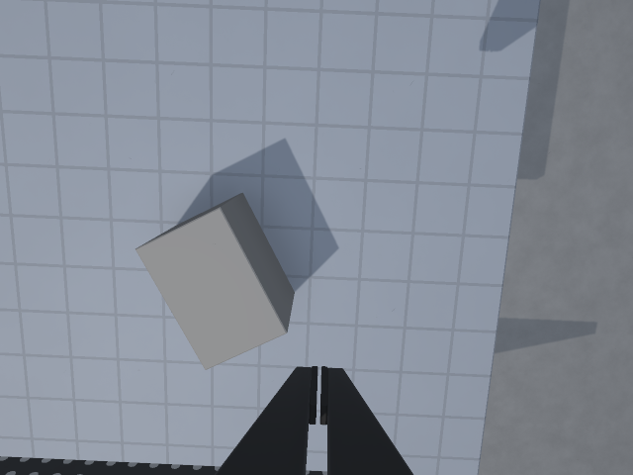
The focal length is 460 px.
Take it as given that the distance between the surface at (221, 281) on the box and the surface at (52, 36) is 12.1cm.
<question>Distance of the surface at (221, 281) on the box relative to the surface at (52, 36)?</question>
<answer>12.1cm</answer>
